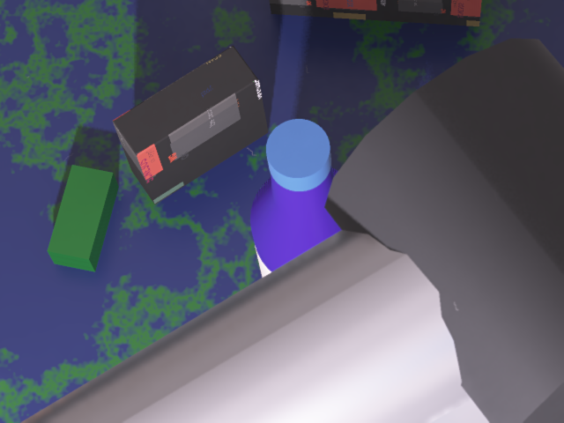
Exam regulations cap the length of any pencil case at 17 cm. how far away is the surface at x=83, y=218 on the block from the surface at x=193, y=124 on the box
~9.4 cm
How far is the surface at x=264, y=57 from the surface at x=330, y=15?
~4.9 cm
